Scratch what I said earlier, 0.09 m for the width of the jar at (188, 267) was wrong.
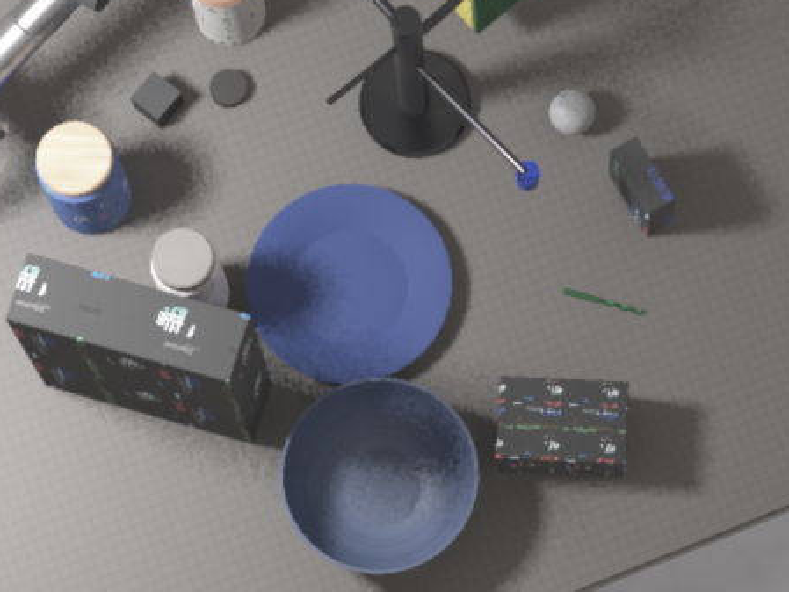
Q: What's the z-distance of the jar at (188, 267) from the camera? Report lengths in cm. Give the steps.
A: Actual size: about 6.5 cm
Edge pixels: (153, 253), (223, 272)
Size in pixels = sqrt((223 - 153)^2 + (272 - 253)^2) = 73 px
Focal length: about 3700 px
Distance = focal length * actual size / size in pixels = 3700 * 6.5 / 73 = 329.5 cm
